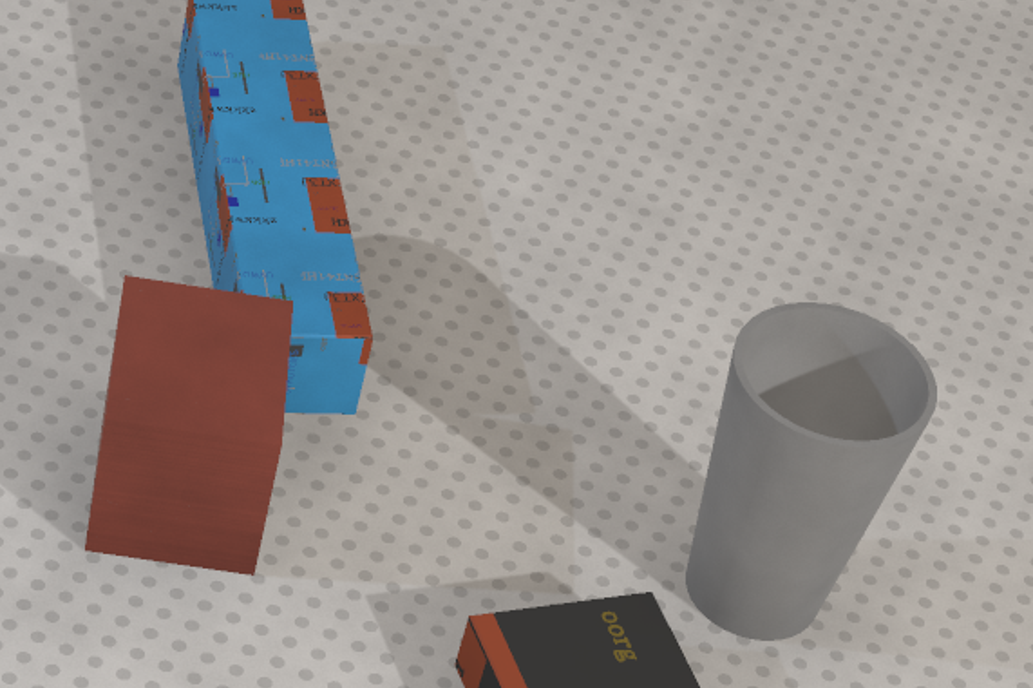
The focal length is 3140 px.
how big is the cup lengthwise Approx. 12 cm.
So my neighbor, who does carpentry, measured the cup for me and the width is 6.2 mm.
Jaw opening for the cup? 6.2 mm can't be right. It looks like about 6.2 cm.
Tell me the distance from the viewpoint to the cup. Approx. 105.2 cm.
